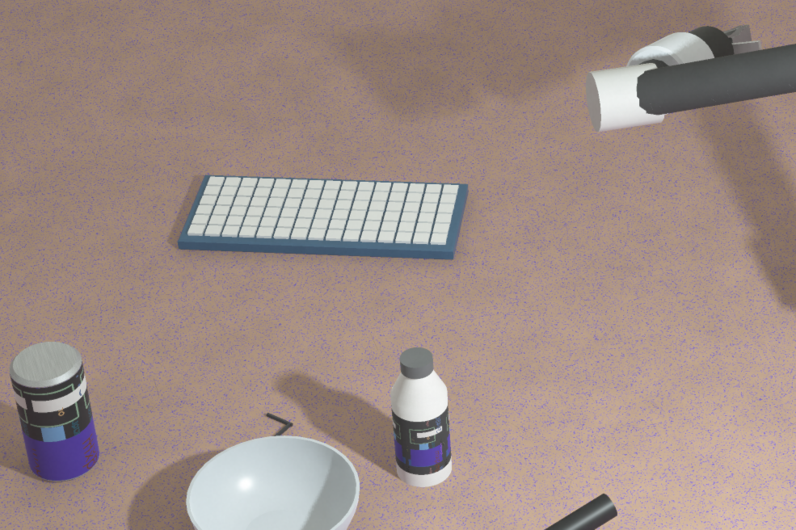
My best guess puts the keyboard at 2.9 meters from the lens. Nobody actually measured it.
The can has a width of 0.06 meters.
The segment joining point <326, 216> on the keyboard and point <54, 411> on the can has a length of 0.47 meters.
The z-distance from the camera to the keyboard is 2.29 meters.
